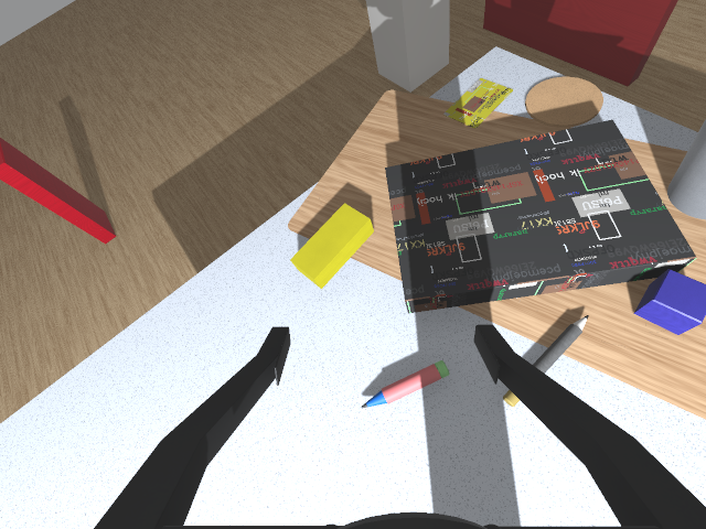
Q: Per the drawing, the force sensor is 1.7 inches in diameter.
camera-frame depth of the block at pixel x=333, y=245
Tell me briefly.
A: The camera is 16.2 inches from the block at pixel x=333, y=245.
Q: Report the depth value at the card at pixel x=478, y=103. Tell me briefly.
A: Looks like 19.7 inches.
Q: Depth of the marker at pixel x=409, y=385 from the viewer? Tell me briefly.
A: I'd estimate 13.3 inches.
